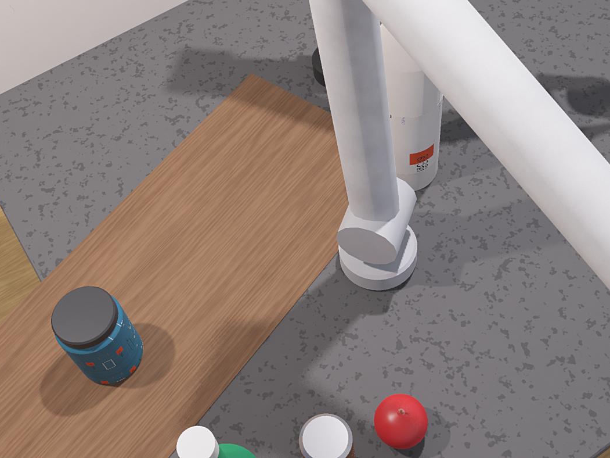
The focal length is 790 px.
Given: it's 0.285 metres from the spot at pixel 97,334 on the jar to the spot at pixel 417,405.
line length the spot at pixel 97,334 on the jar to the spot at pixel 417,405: 0.285 metres
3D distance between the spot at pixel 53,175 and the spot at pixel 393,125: 0.405 metres
